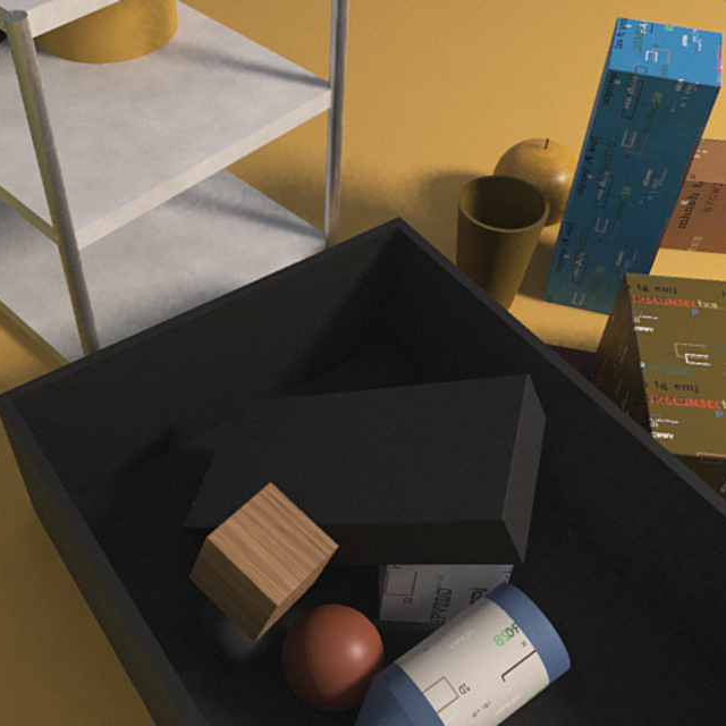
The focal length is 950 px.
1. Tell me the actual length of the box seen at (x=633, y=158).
22.3 cm.
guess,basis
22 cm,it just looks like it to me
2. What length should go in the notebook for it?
22.3 cm.
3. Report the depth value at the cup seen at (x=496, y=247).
70.5 cm.
